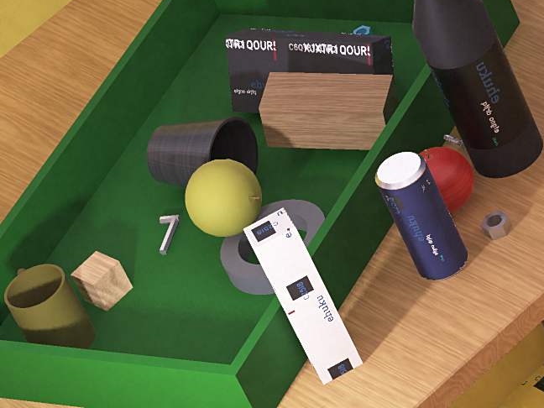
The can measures 5 cm across.
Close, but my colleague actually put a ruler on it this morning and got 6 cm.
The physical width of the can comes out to 6 cm.
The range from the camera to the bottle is 441 cm.
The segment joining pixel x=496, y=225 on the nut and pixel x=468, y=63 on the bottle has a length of 19 cm.
